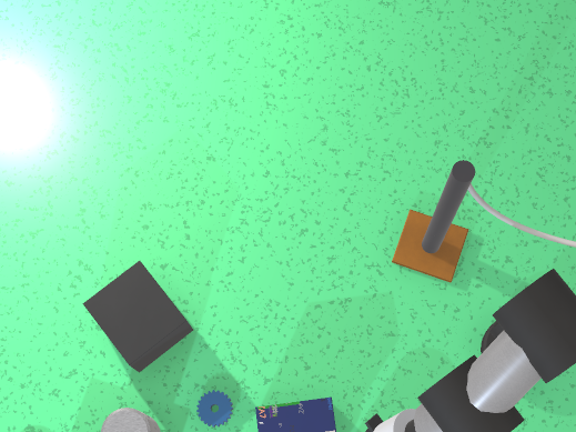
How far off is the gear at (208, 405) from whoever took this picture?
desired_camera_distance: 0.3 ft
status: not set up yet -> around 5.2 ft
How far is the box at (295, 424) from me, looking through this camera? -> around 4.9 ft
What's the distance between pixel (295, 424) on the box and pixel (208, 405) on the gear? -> around 0.5 ft
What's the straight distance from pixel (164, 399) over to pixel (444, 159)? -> around 2 ft
